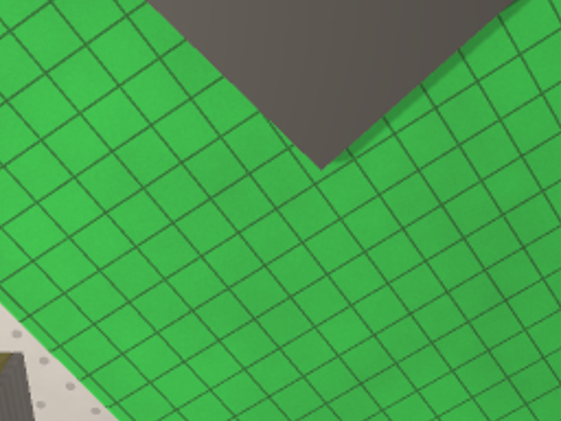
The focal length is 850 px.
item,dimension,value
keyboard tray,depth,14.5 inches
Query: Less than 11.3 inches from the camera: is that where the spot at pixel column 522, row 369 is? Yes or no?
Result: yes
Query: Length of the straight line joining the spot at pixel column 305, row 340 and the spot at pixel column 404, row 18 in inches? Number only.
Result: 3.7
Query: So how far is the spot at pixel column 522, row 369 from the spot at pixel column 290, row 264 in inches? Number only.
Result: 3.1
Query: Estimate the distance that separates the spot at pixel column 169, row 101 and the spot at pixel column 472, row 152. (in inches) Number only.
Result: 3
